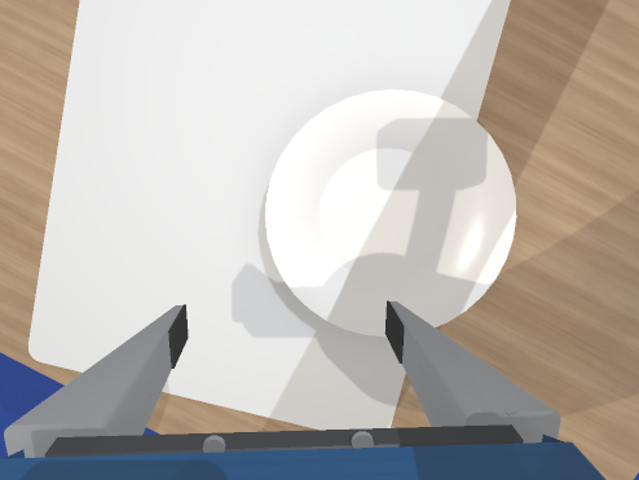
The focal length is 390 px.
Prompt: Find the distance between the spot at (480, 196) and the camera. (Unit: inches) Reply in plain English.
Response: In camera coordinates, the spot at (480, 196) has a depth of 9.7 inches.

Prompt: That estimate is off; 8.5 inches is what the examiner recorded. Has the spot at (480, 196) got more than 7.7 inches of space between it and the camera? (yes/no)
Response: yes

